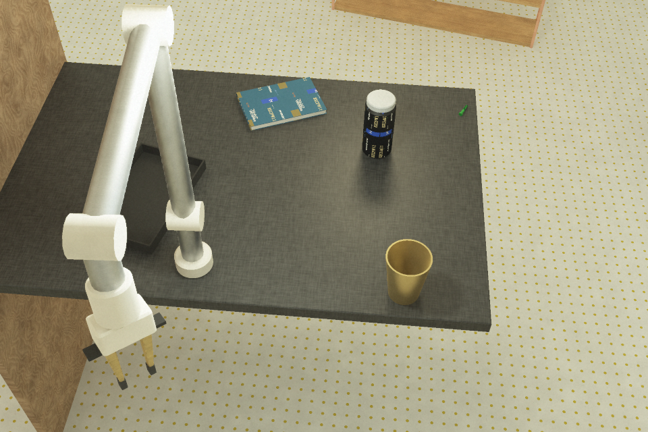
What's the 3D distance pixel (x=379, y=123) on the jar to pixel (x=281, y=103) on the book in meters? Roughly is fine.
0.3 meters.
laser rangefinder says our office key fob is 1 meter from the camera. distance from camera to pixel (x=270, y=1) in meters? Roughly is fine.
3.4 meters.
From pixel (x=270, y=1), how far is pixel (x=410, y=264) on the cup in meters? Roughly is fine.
2.3 meters.
